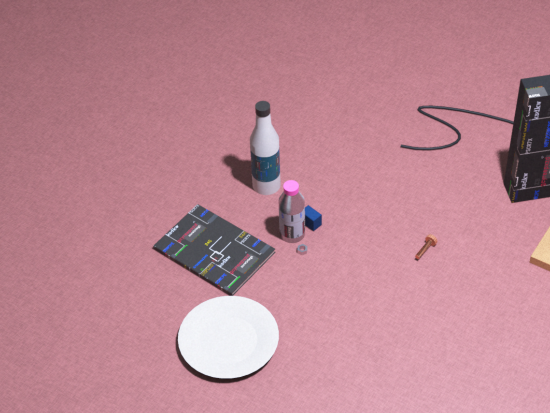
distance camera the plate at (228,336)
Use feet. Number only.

7.7

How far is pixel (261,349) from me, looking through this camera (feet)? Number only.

7.6

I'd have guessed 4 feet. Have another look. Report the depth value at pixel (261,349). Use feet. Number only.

7.6

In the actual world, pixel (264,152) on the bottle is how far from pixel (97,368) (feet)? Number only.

1.8

